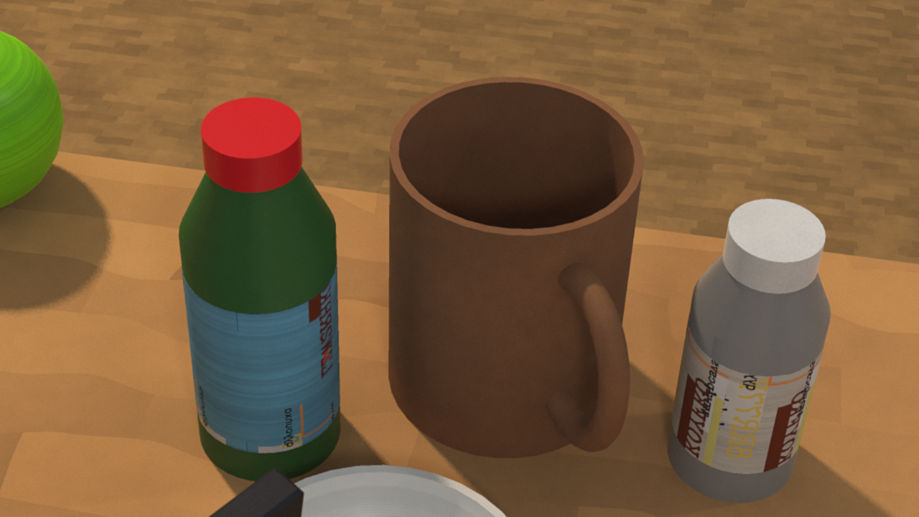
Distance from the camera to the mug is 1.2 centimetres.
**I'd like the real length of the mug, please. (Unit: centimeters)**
About 13.1 centimetres

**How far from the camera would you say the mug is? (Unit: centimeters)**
That 1.2 centimetres doesn't fit this picture. I'd estimate 53.8 centimetres.

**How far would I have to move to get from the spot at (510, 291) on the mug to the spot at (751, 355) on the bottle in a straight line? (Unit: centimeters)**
About 7.8 centimetres

